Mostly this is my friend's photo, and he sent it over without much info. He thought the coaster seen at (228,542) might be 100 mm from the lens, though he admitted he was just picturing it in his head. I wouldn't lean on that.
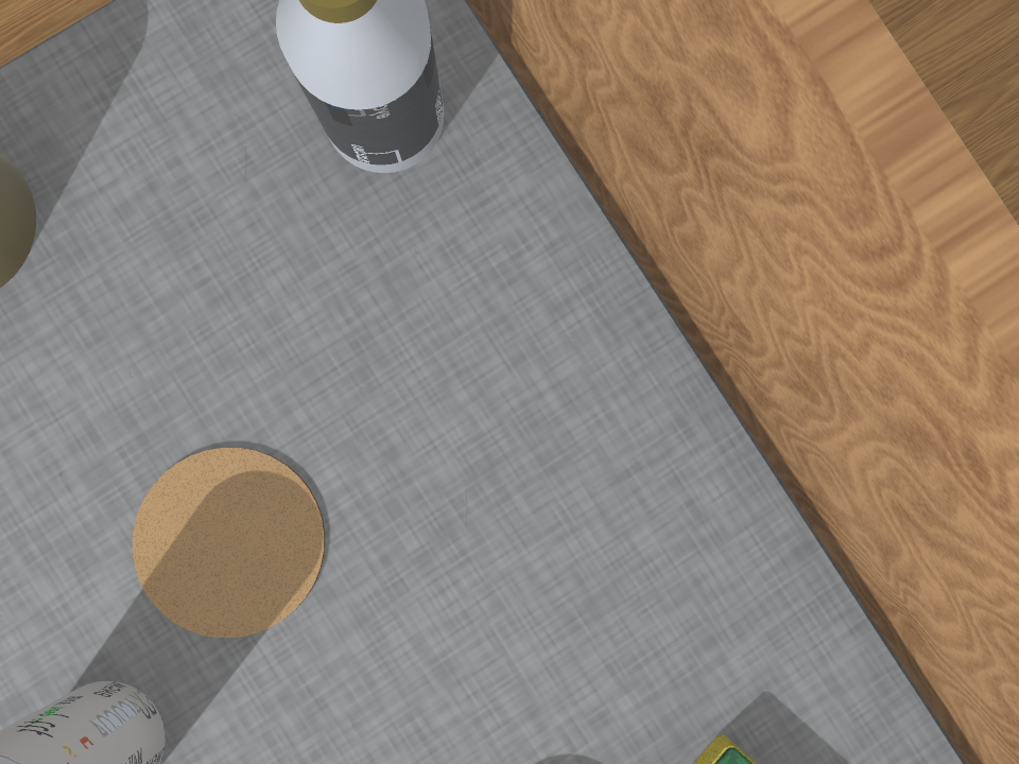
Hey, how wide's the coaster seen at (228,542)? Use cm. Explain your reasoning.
Depth ≈ 51.7 cm
Edges: (133, 542), (324, 542)
Size in the image = 324 - 133 = 191 px
Focal length ≈ 1130 px
Actual size = depth * size in the image / focal length = 51.7 * 191 / 1130 = 8.7 cm
